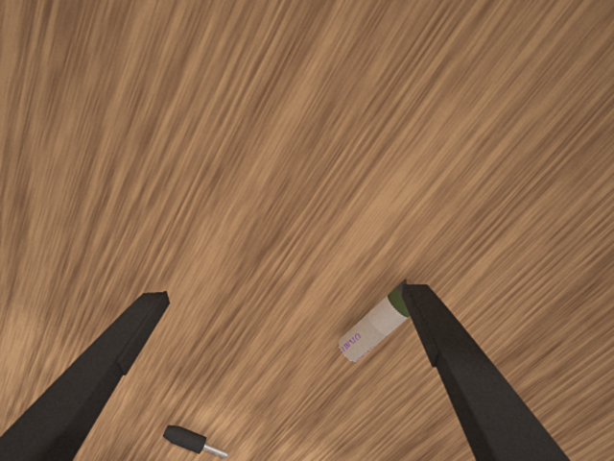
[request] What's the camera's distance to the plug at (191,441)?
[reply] around 20.7 centimetres
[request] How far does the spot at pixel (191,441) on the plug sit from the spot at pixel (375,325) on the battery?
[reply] around 14.8 centimetres
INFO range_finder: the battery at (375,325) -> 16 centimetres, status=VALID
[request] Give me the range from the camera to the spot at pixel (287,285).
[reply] around 16.8 centimetres
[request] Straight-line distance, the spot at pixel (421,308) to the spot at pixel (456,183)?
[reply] around 7.4 centimetres
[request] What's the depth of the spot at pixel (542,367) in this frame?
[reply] around 18.3 centimetres
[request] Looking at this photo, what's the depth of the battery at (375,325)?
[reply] 16 centimetres
